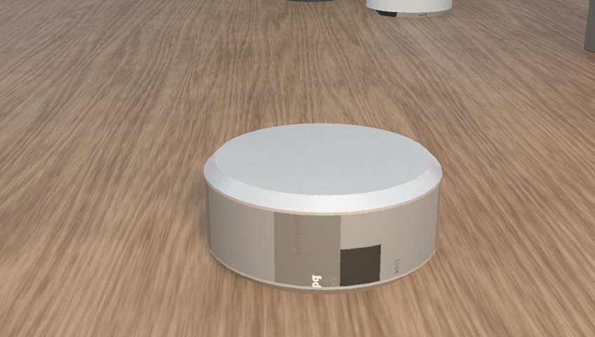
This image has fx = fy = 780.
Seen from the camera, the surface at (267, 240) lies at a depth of 250 mm.
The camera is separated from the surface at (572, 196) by 334 mm.
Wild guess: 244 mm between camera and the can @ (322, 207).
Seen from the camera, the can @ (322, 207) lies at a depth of 242 mm.
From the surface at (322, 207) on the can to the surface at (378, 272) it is 30 mm.
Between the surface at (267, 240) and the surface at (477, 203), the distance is 115 mm.
